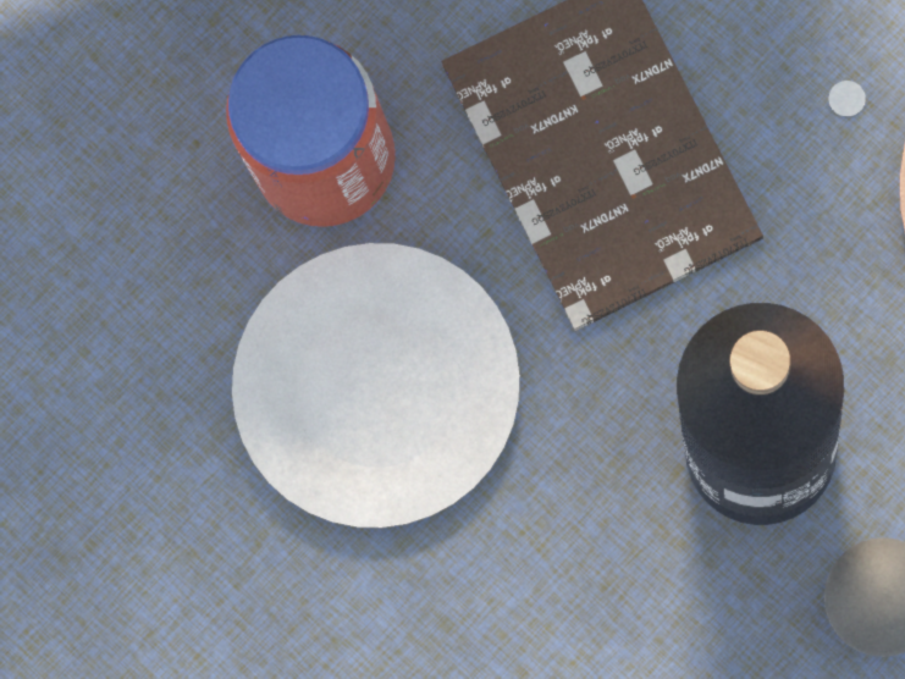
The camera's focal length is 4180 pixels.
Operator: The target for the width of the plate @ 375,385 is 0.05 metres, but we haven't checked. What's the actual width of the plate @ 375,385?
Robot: 0.16 metres
